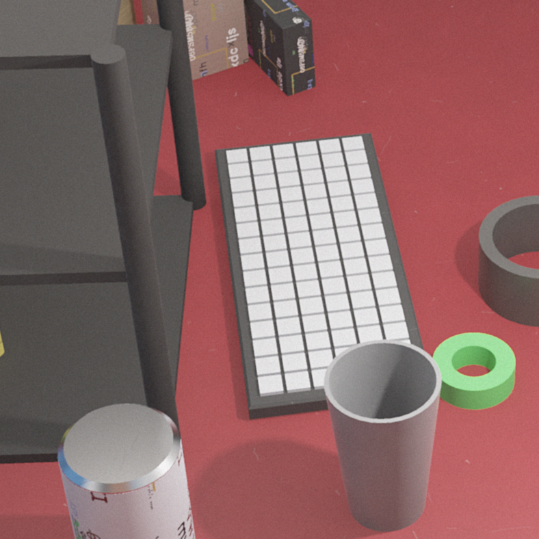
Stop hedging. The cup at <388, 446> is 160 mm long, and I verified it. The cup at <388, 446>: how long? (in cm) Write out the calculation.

Physical size: about 16.0 cm (your figure)
Answer: 16.0 cm
